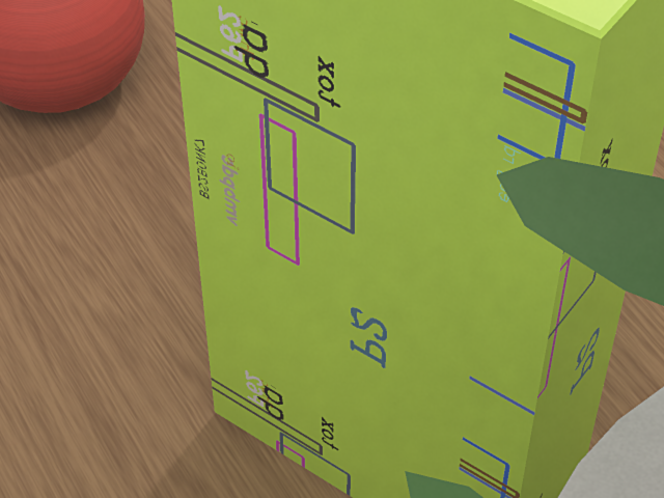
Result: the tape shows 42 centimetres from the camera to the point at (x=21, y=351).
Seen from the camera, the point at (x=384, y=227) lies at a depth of 30 centimetres.
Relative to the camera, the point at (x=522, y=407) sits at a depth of 31 centimetres.
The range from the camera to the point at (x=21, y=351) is 42 centimetres.
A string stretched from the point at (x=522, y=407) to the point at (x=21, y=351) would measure 17 centimetres.
